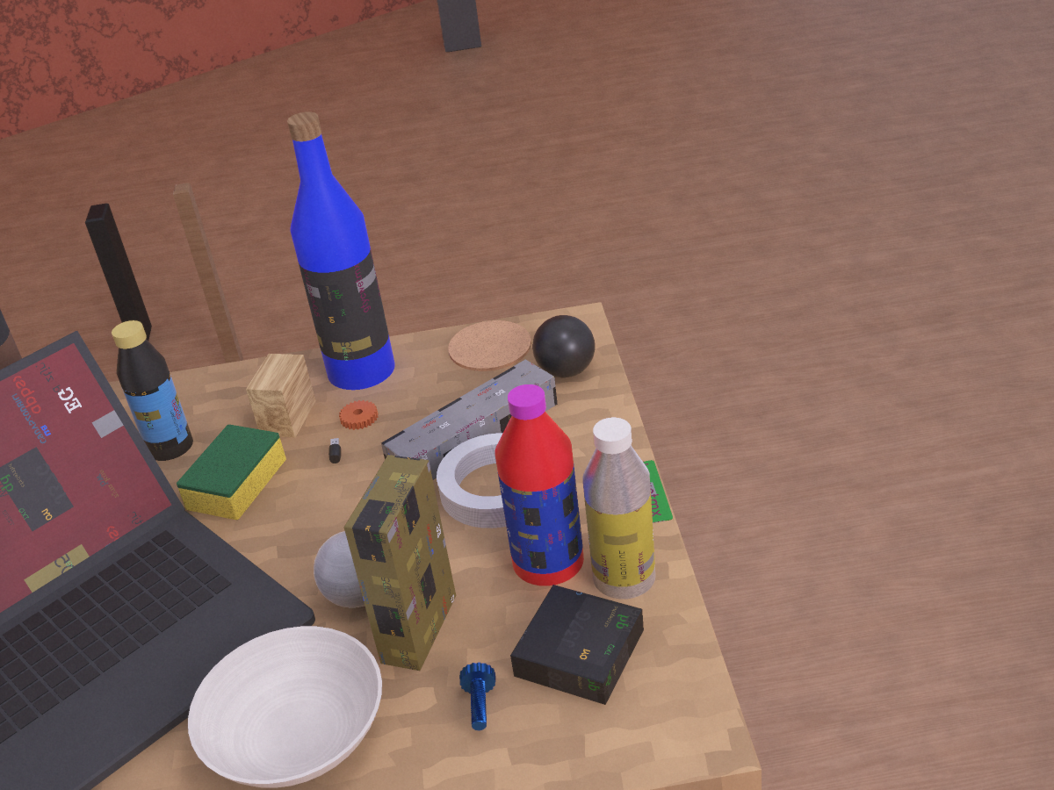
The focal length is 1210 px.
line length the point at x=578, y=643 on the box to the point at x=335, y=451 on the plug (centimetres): 37.3
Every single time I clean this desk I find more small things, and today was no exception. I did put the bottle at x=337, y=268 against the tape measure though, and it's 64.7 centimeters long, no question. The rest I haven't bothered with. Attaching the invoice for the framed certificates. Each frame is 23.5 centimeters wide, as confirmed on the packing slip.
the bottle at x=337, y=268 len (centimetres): 64.7
